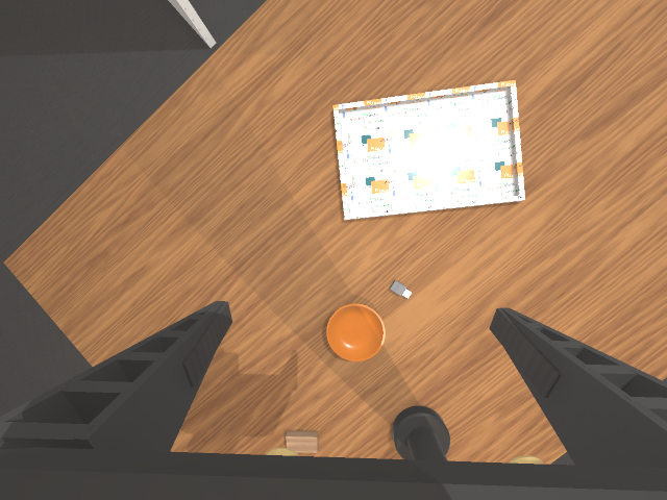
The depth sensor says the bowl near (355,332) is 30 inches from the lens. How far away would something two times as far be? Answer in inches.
That comes to 60 inches.

